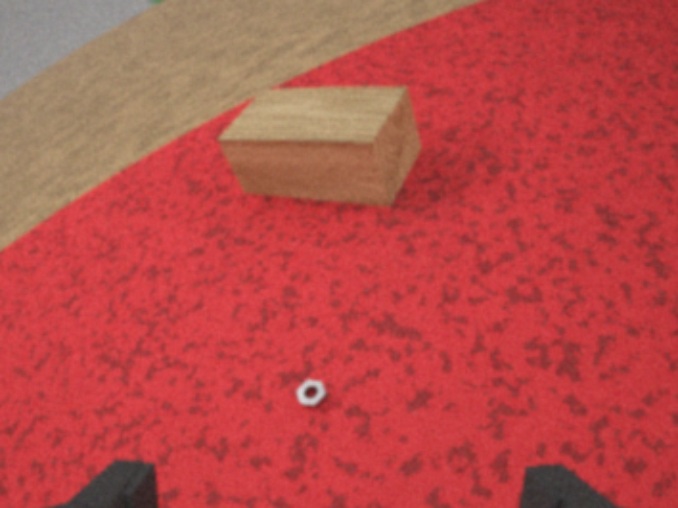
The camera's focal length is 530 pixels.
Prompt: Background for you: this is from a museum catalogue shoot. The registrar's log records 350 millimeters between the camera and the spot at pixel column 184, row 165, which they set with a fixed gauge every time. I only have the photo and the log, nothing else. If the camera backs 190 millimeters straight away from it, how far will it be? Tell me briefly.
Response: It works out to 540 millimeters.

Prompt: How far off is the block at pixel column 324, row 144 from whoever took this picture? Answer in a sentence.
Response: The camera sees the block at pixel column 324, row 144 at a depth of 248 millimeters.

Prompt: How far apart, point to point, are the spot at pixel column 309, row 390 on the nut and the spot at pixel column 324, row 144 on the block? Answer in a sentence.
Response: The direct distance between the spot at pixel column 309, row 390 on the nut and the spot at pixel column 324, row 144 on the block works out to 115 millimeters.

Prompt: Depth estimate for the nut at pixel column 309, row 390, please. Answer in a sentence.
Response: The nut at pixel column 309, row 390 sits 199 millimeters from the camera.

